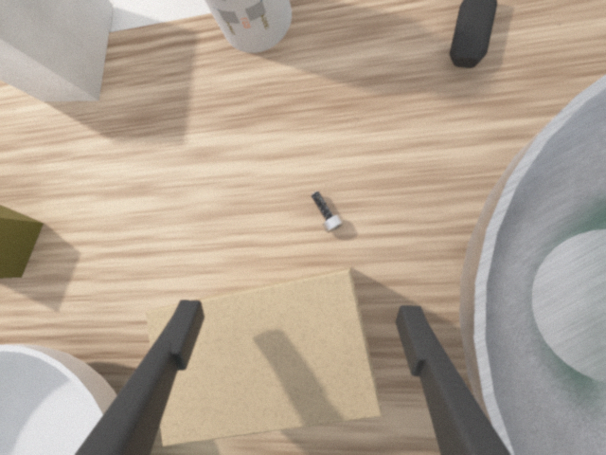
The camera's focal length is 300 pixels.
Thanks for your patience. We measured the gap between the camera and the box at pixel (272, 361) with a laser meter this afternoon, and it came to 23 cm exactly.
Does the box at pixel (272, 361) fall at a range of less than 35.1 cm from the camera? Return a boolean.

true

